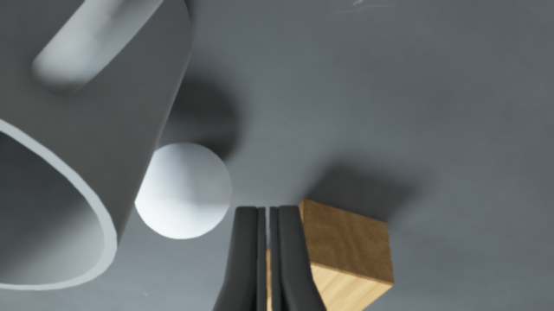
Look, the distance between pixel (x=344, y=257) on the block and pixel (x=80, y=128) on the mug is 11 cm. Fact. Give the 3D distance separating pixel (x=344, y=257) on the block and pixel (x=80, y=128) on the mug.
11 cm.

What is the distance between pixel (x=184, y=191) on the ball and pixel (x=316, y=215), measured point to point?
5.6 cm.

